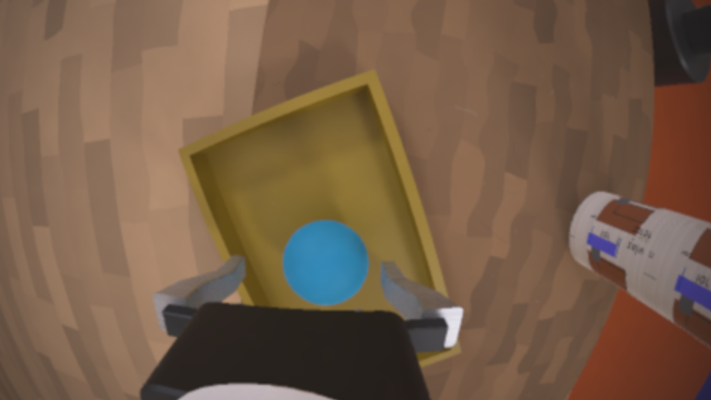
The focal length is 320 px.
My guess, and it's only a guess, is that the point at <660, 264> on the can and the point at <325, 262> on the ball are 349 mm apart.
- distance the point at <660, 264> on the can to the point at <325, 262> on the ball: 164 mm.
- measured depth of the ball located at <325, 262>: 135 mm.
